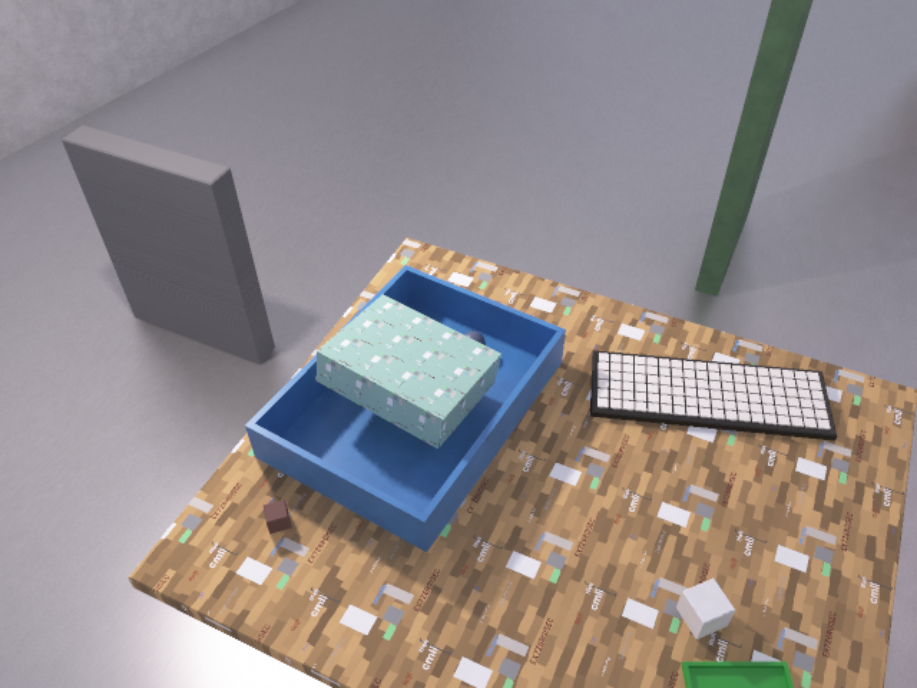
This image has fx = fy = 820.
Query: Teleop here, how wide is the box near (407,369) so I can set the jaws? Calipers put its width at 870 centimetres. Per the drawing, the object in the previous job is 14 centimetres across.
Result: It looks closer to 22.4 centimetres, so I'd double-check that 870 centimetres.
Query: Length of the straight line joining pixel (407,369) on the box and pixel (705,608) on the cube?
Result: They're about 49.6 centimetres apart.
